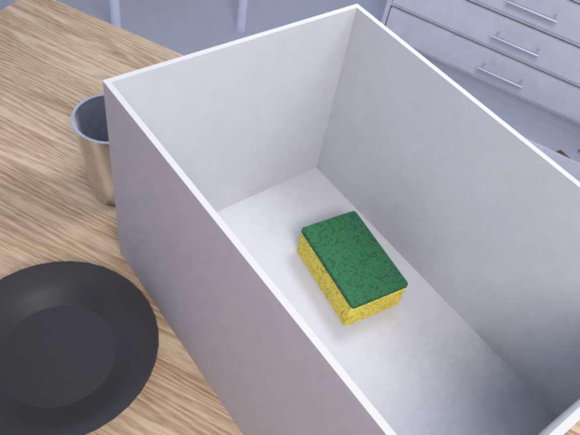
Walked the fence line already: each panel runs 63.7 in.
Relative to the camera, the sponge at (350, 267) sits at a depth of 24.3 in.
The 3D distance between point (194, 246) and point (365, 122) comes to 10.8 in.
